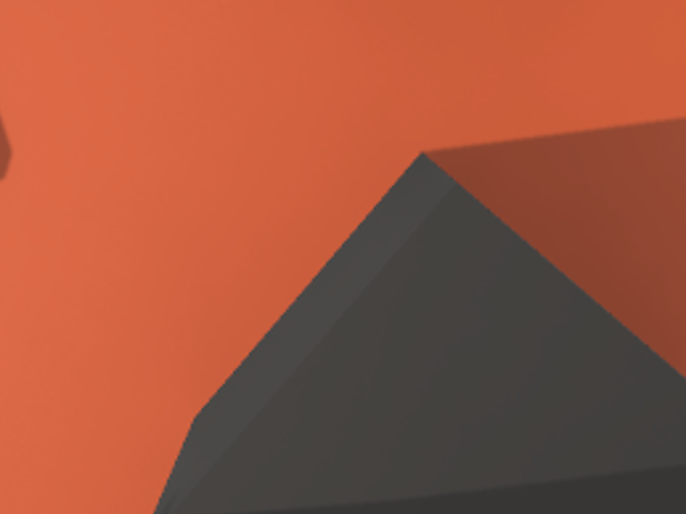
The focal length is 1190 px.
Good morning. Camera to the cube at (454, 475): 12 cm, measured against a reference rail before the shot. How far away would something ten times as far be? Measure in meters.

1.2 meters.

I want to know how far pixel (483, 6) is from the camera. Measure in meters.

Approx. 0.162 meters.

